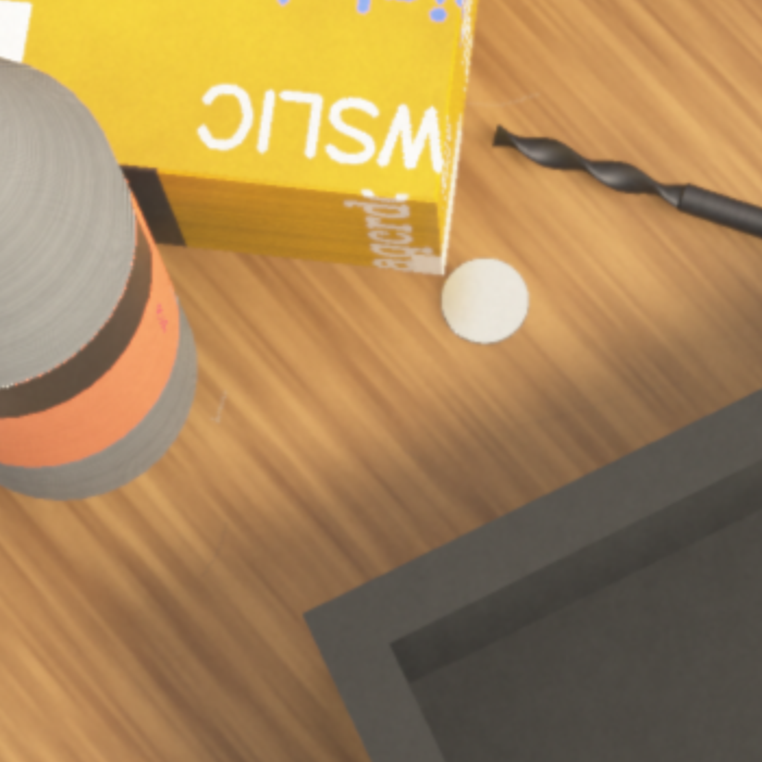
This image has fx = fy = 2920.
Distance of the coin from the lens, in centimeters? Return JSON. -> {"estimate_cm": 67.9}
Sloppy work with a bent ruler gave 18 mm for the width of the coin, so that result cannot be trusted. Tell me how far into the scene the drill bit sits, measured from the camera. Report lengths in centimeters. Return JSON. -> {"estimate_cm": 68.3}
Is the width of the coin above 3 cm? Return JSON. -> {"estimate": false}
